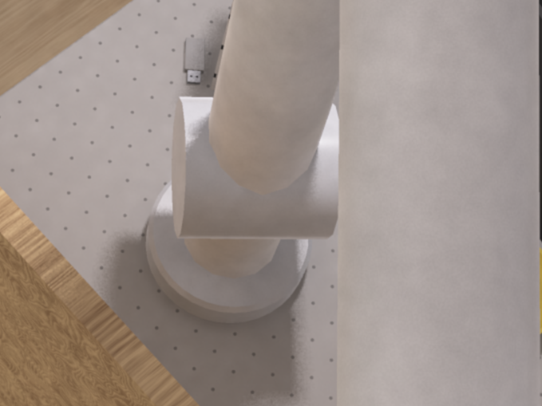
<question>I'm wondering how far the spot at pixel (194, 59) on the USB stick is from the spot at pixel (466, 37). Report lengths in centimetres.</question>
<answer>approximately 79cm</answer>
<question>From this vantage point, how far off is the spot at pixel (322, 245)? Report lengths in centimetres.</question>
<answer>approximately 131.4cm</answer>
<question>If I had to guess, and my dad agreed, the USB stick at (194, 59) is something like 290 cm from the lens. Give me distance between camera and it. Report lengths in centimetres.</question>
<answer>approximately 135.7cm</answer>
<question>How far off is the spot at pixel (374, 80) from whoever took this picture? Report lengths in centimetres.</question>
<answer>approximately 59.2cm</answer>
